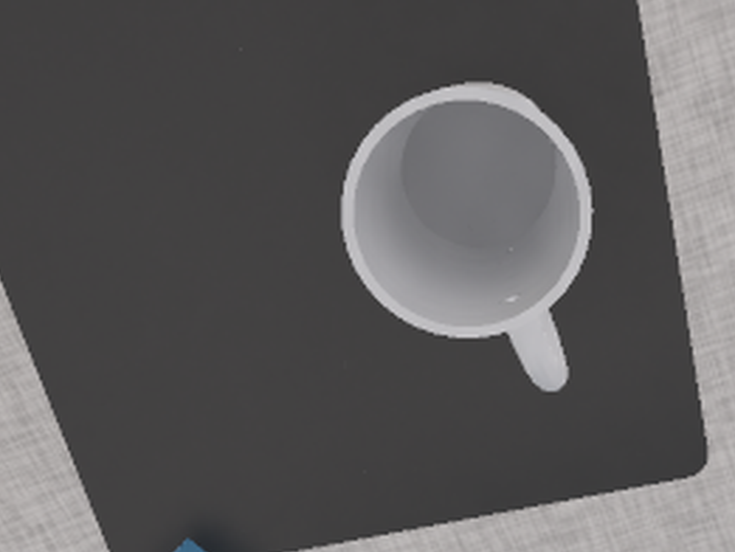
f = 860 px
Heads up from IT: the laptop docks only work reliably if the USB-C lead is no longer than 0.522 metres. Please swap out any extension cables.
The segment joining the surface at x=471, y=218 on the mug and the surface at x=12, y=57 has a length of 0.183 metres.
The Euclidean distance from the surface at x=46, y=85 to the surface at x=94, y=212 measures 0.049 metres.
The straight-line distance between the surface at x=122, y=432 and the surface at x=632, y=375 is 0.219 metres.
